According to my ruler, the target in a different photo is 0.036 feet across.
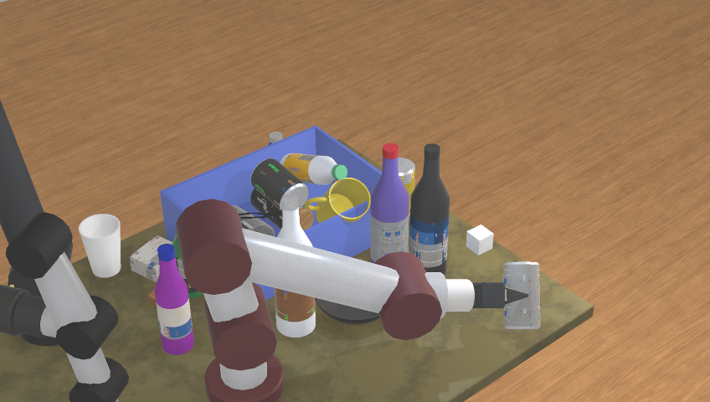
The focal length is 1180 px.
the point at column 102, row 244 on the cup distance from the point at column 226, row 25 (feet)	8.7
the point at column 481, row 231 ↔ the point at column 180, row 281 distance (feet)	2.2
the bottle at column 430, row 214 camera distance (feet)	7.4
